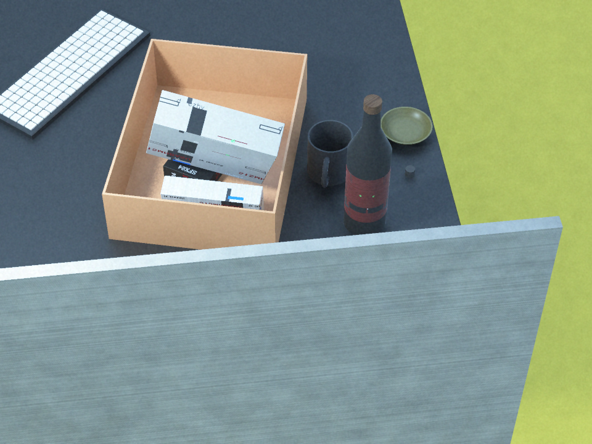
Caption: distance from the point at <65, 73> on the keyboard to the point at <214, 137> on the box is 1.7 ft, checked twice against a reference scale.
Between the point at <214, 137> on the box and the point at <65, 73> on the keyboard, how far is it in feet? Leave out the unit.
1.7
